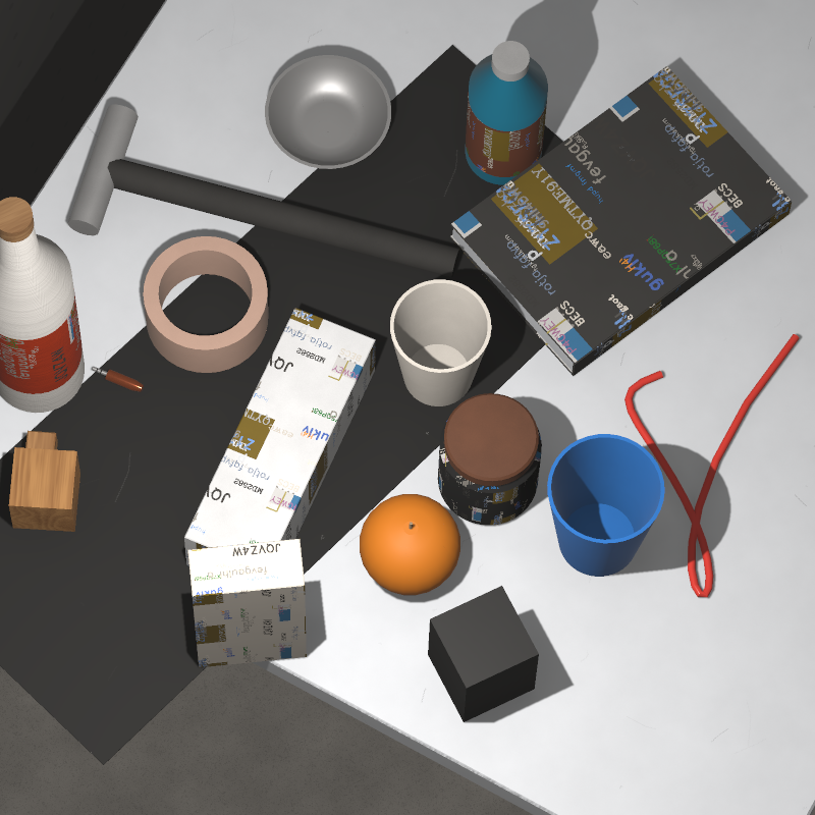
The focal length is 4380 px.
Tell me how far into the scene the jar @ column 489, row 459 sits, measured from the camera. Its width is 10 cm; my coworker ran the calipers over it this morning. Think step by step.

Physical size = 10.0 cm (your figure)
Opposite edges: (439, 454), (539, 464)
Size in pixels = √((539 - 439)² + (464 - 454)²) = 100 px
Depth = focal length × physical size / size in pixels = 4380 × 10.0 / 100 = 438.0 cm
